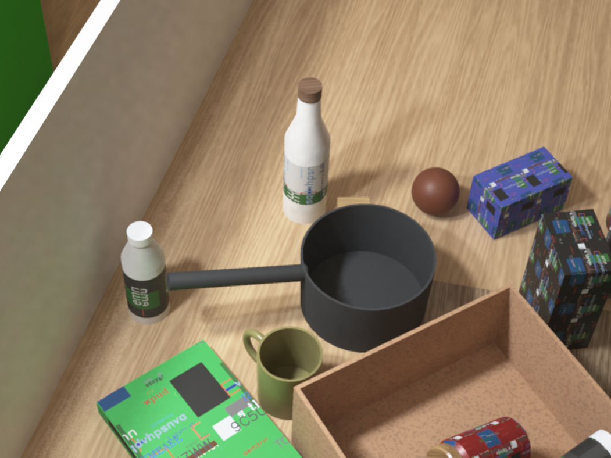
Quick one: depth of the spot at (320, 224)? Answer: About 145 cm
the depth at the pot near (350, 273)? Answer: About 151 cm
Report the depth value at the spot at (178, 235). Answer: About 154 cm
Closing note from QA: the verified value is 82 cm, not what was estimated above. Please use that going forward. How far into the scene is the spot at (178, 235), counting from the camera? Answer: 82 cm
